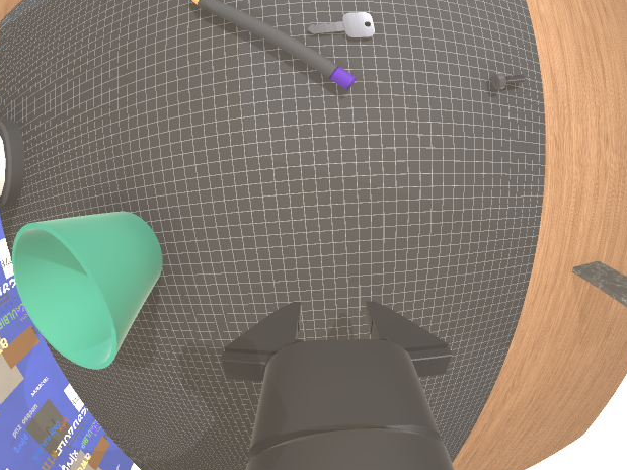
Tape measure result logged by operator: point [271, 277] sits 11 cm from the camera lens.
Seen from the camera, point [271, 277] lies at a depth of 11 cm.
